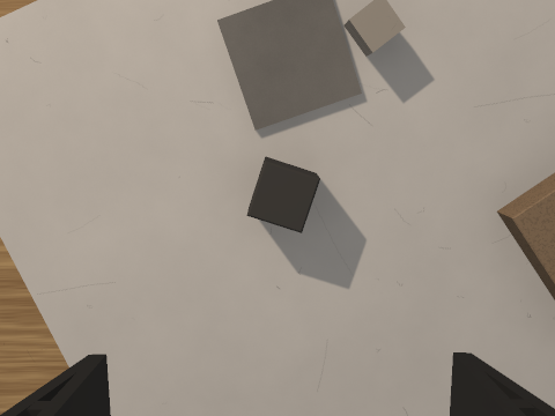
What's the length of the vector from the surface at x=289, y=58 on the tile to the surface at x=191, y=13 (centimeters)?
approximately 6.7cm
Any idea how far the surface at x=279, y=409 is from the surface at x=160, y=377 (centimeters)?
approximately 8.7cm
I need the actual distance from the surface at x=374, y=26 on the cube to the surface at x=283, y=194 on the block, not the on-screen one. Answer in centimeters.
approximately 11.2cm
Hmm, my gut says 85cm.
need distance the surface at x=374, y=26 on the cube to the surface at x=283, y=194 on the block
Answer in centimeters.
approximately 11.2cm
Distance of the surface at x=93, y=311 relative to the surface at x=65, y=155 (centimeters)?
approximately 10.7cm
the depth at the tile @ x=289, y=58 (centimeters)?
approximately 35.3cm
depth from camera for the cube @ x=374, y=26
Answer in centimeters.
approximately 33.2cm
